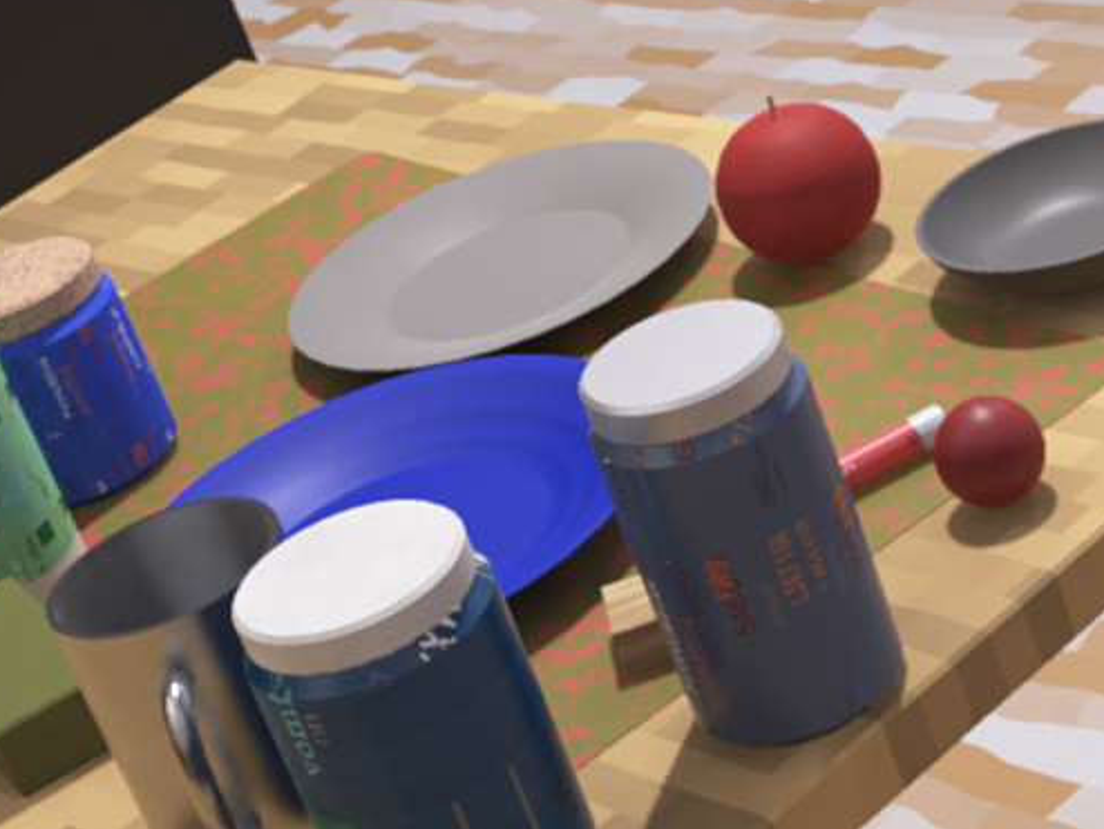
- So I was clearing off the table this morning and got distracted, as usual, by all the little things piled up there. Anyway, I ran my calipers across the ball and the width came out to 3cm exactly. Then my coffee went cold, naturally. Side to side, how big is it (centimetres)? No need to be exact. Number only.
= 3
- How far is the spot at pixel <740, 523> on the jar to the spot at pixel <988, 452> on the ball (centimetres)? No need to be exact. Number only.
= 11
